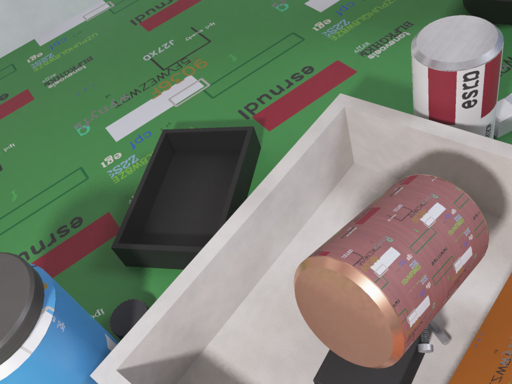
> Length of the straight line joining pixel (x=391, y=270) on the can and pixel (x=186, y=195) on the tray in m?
0.297
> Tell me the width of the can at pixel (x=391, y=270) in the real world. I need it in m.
0.07
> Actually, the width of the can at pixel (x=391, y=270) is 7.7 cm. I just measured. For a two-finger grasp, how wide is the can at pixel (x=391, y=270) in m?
0.077
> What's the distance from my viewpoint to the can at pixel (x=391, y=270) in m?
0.308
